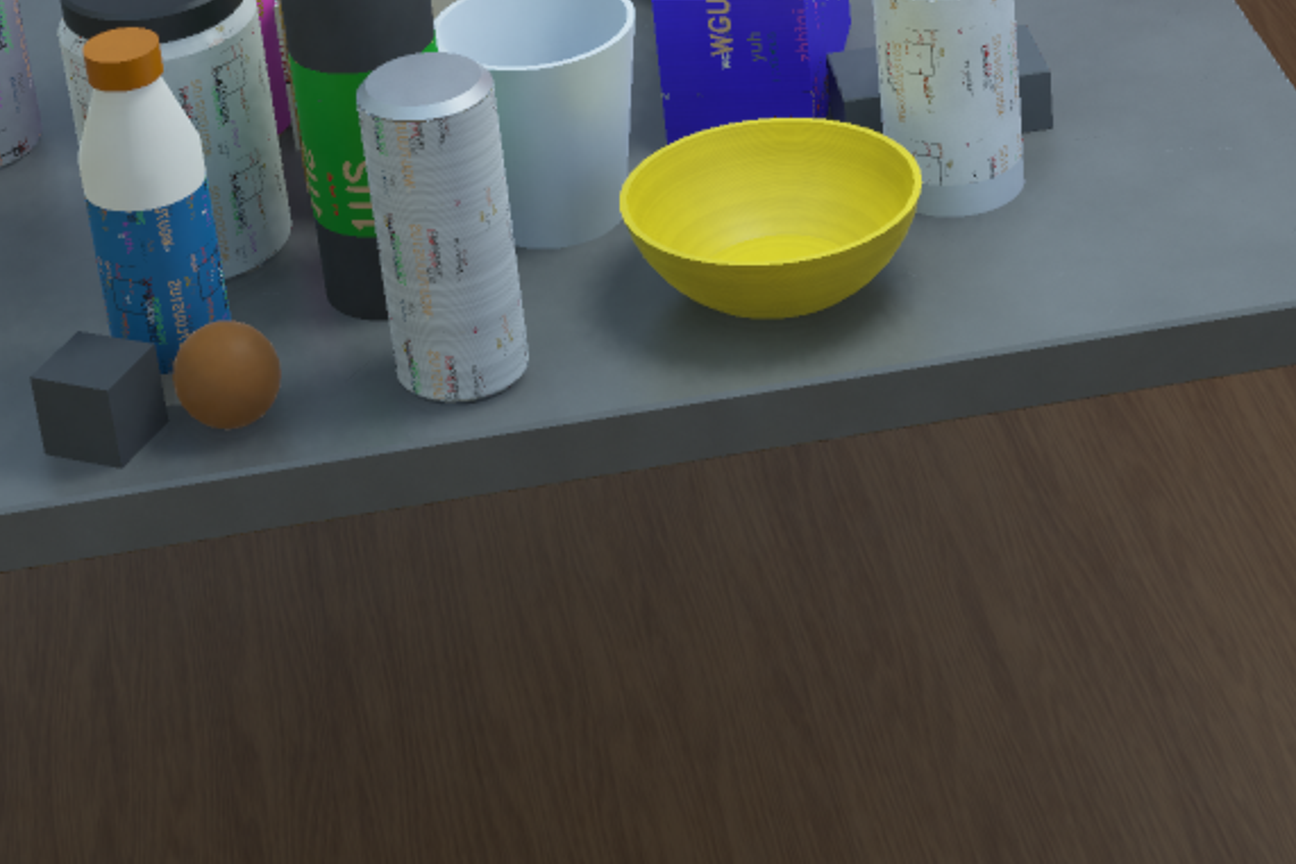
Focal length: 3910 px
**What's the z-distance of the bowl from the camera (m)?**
about 1.62m

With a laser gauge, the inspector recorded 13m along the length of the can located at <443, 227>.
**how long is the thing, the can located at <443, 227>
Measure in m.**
13m can't be right. It looks like about 0.14m.

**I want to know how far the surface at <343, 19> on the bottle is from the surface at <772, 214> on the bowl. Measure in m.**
about 0.21m

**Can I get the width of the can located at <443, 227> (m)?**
about 0.05m

